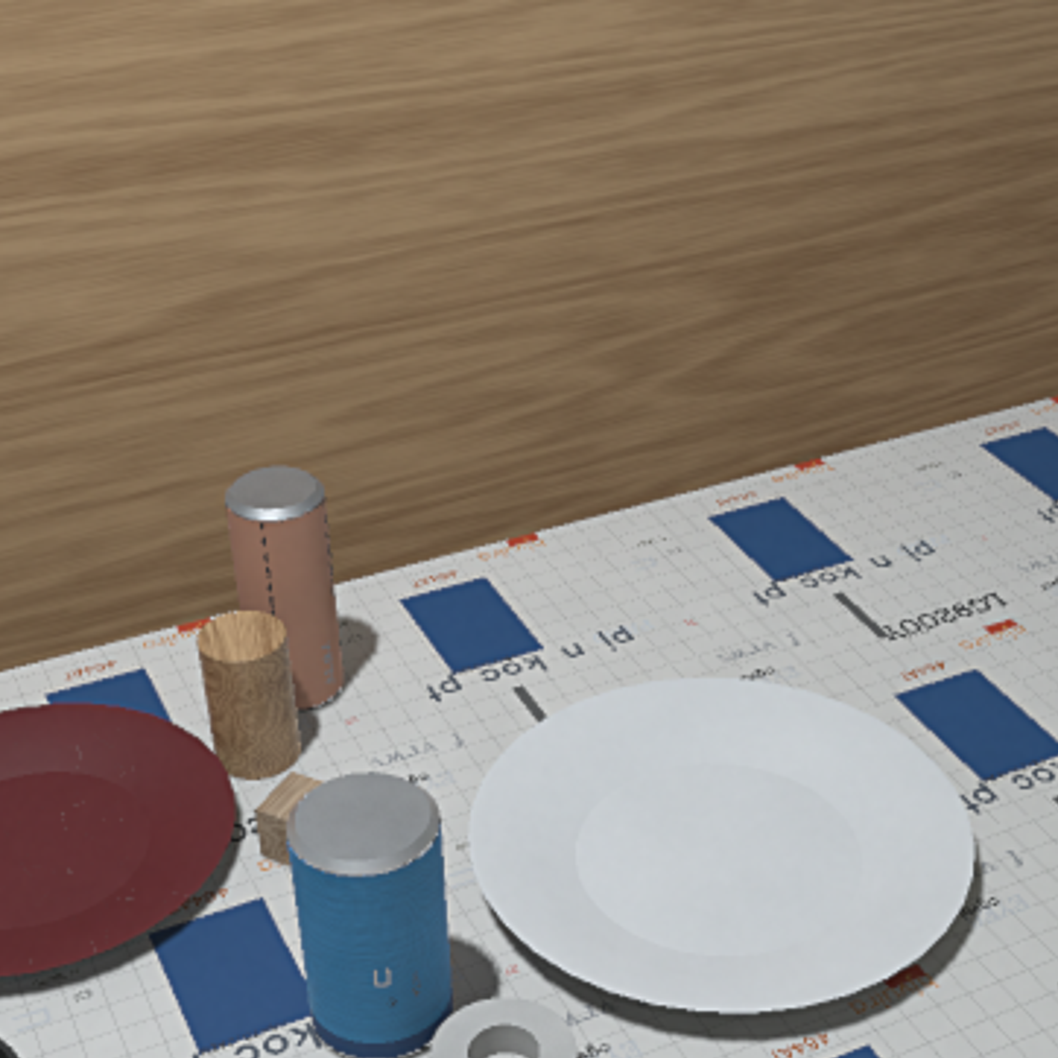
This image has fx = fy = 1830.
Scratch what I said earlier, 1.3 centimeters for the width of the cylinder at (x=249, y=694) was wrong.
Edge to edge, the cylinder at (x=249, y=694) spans 4.2 centimeters.
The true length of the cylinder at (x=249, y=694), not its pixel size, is 9.2 centimeters.
